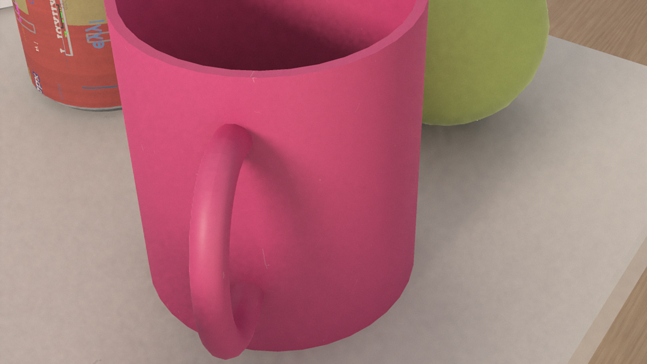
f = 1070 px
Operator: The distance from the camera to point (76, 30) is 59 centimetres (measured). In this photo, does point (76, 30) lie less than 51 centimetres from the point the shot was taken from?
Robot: No
